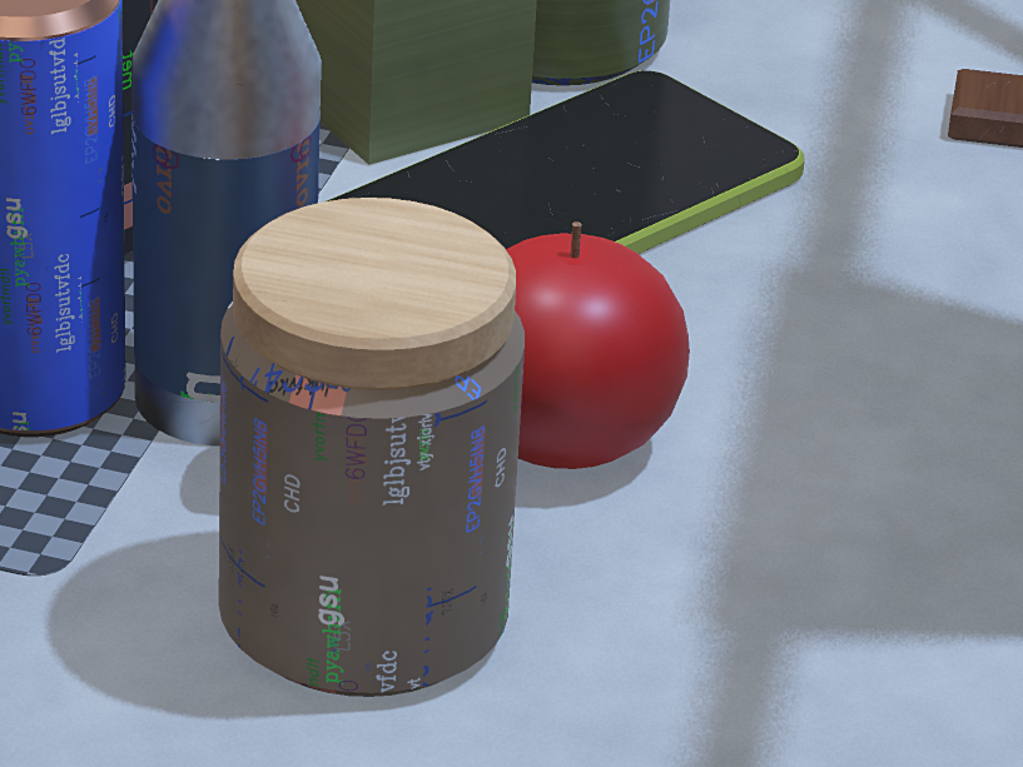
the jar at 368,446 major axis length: 128 millimetres
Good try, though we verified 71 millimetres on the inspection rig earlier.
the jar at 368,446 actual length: 71 millimetres
